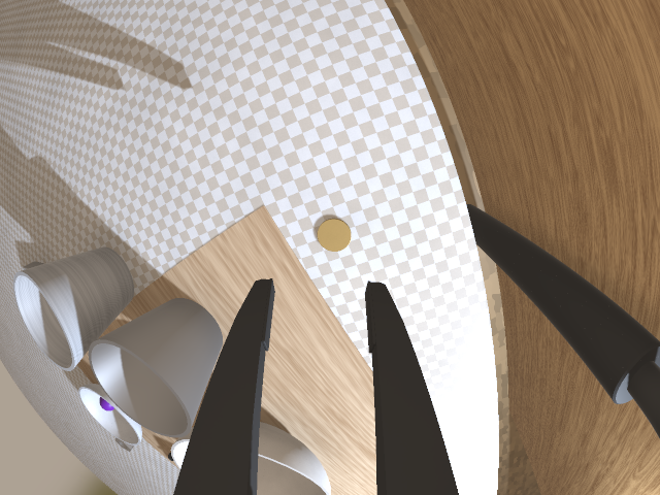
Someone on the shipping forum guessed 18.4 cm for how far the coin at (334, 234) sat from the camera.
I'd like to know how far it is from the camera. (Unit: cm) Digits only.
19
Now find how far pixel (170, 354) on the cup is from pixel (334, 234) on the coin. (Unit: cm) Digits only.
13.2
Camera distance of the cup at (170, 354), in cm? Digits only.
16
